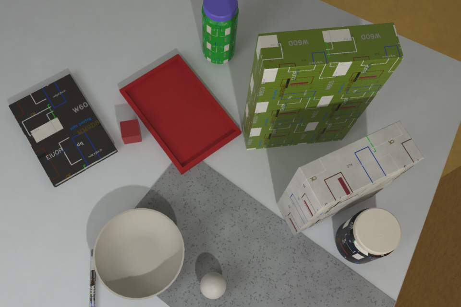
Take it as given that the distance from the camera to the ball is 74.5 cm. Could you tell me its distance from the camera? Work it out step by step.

Distance = 74.5 cm (your figure)
So the depth is 74.5 cm.
